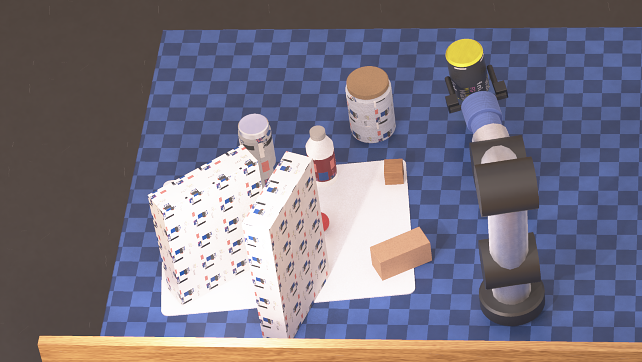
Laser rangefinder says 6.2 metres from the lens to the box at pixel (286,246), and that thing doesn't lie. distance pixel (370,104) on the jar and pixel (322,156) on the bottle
Approximately 0.19 metres.
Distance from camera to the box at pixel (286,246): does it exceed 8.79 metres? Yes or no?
No.
